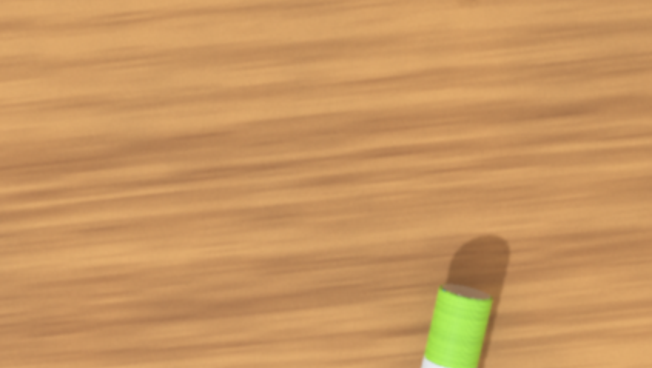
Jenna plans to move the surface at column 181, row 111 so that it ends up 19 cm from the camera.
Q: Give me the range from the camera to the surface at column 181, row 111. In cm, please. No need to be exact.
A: 28
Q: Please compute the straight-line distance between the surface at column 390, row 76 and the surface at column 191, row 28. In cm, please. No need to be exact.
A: 7
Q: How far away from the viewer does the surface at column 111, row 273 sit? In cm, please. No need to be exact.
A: 28
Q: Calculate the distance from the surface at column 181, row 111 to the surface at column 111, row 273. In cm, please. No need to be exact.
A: 6
